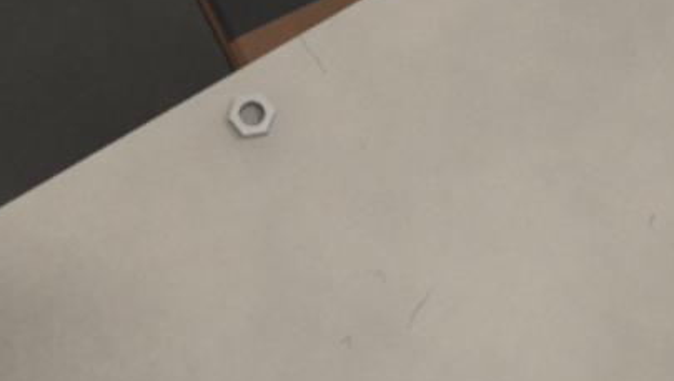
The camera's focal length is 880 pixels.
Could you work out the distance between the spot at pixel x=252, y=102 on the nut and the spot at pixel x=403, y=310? 6.1 cm.
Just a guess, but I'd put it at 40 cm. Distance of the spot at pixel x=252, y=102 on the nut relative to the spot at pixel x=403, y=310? 6.1 cm.
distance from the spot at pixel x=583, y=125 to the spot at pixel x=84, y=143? 70.1 cm.
